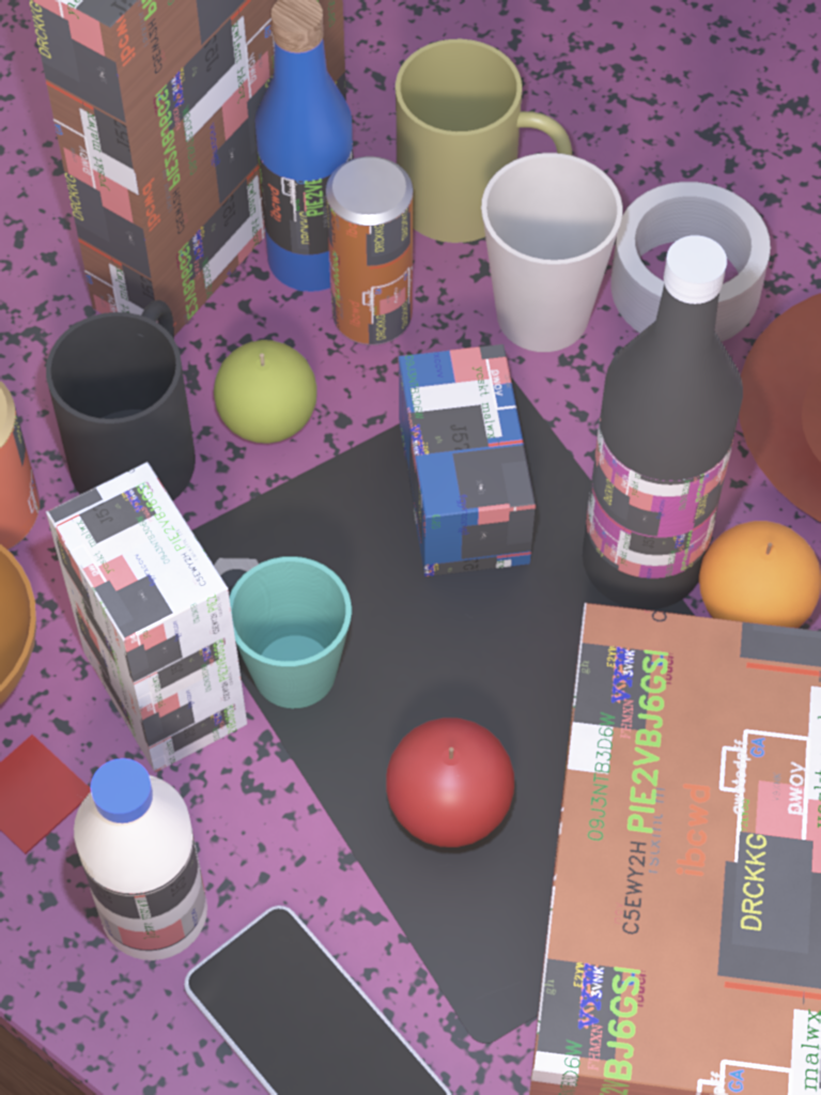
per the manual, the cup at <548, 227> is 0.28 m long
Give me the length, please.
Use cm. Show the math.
Actual size ~ 28.0 cm (from the question)
There's nothing to calculate: the length is 28.0 cm.
